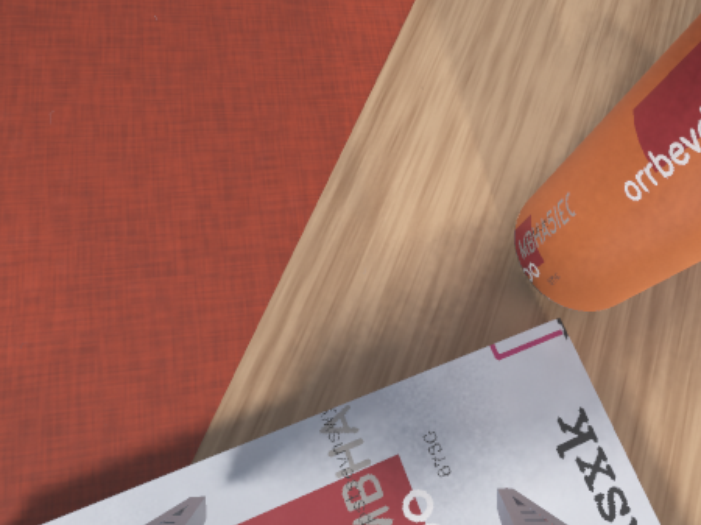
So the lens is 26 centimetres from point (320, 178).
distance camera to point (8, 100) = 25 centimetres
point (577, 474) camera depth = 21 centimetres
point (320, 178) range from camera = 26 centimetres
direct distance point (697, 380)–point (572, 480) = 8 centimetres
